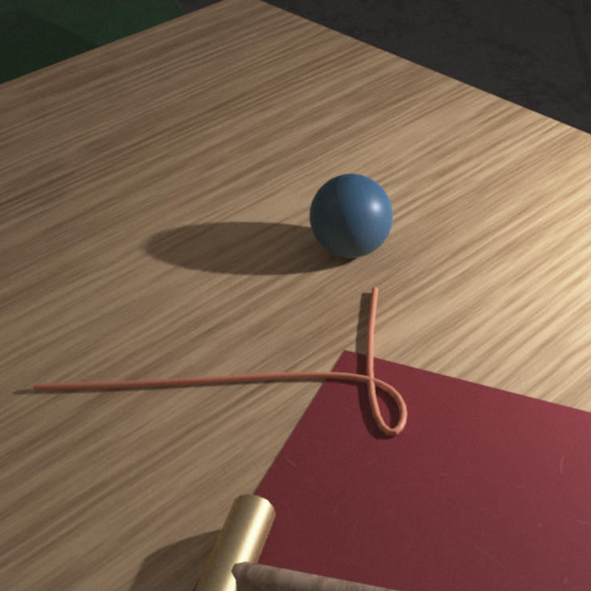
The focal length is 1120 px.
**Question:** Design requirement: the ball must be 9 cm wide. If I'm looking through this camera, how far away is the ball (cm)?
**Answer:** 86.2 centimeters

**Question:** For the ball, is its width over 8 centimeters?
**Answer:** Nope

